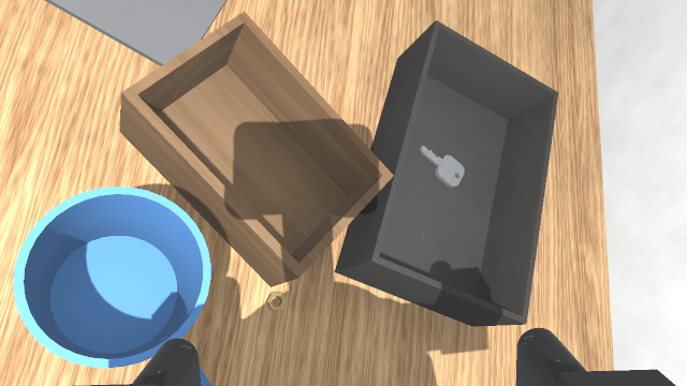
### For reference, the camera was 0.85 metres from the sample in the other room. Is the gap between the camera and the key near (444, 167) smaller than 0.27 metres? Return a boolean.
false

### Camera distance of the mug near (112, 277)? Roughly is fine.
0.27 metres

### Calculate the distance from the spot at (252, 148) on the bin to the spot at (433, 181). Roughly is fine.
0.13 metres

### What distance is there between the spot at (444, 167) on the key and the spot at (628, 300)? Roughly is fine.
0.35 metres

